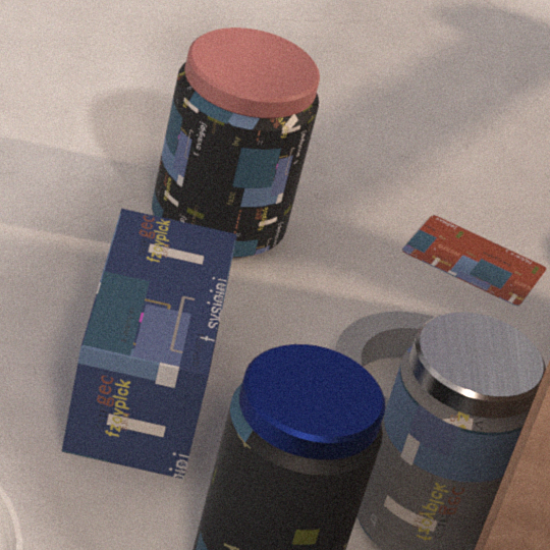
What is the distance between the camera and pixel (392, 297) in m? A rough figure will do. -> 1.17 metres
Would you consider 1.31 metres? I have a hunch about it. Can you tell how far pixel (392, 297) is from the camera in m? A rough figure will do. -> 1.17 metres
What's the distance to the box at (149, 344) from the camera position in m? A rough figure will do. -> 0.96 metres
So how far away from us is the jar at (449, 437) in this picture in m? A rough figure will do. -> 0.92 metres
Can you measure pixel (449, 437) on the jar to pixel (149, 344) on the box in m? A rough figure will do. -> 0.16 metres
